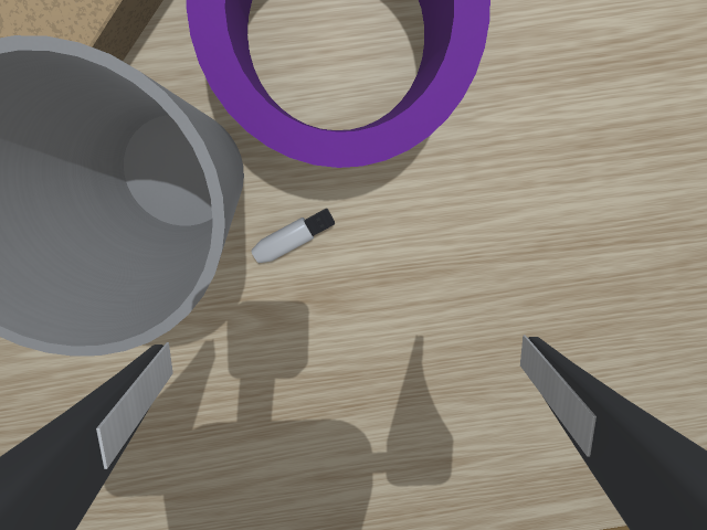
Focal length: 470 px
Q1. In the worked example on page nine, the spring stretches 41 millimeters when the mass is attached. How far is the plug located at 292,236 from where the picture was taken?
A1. Roughly 215 millimeters

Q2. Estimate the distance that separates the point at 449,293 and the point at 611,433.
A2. Roughly 154 millimeters

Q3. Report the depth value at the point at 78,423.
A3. Roughly 84 millimeters

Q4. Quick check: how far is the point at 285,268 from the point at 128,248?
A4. Roughly 72 millimeters

